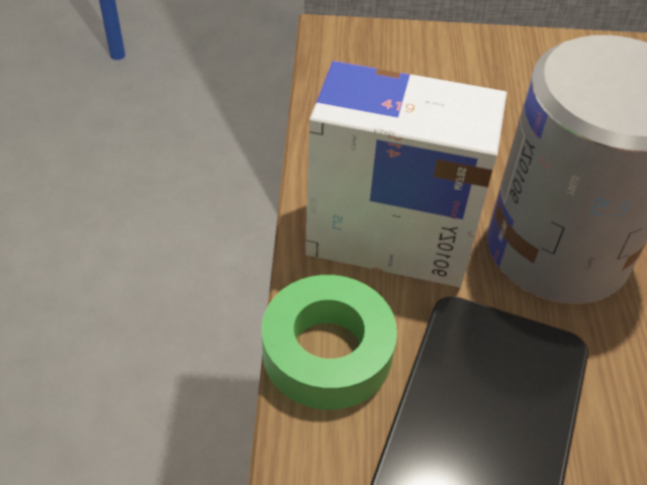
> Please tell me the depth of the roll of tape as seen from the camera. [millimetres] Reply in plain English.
347 mm from the camera.
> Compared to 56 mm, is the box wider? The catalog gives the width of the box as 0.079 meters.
Yes
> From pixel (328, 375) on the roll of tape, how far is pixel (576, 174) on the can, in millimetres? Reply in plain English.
Straight line: 133 mm.
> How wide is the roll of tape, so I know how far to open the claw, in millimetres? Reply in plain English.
59 mm wide.
